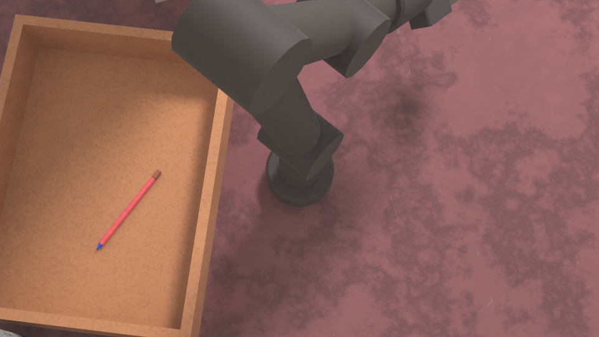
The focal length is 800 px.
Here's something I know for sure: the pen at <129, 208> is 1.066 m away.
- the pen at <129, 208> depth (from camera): 1.066 m.
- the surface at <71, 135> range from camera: 1.103 m.
